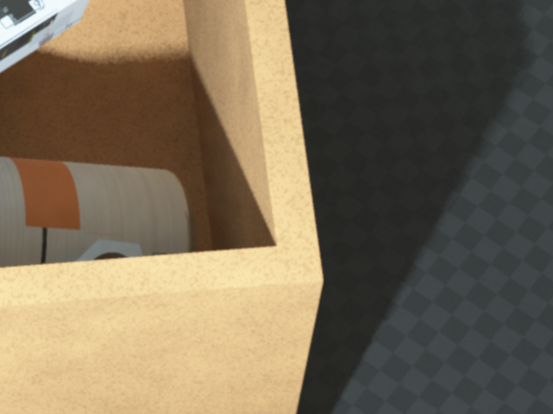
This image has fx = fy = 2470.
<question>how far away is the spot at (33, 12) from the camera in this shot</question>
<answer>85.3cm.</answer>
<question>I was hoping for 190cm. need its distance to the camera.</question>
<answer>85.3cm.</answer>
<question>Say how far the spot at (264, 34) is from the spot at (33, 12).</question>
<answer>9.6cm.</answer>
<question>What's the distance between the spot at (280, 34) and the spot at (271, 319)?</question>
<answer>9.3cm.</answer>
